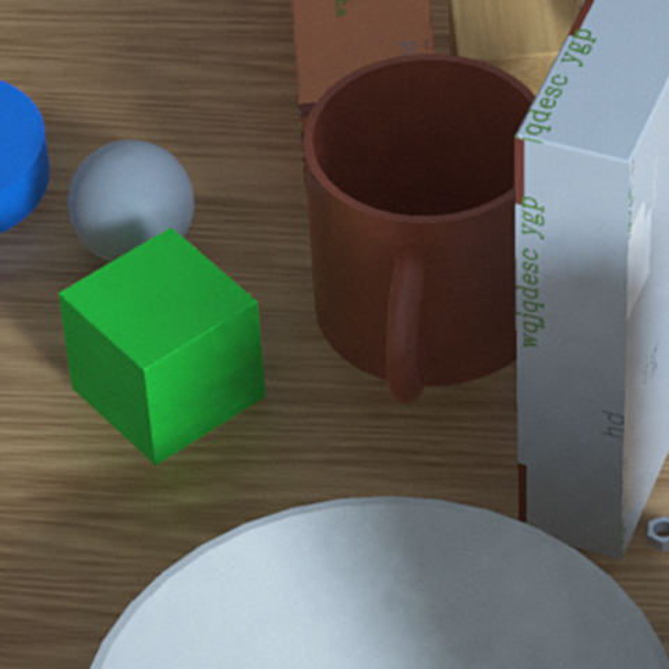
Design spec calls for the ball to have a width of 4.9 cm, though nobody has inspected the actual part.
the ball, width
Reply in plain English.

Probably around 4.1 cm.

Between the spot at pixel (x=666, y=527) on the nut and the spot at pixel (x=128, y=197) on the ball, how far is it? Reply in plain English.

The distance is about 21.5 cm.

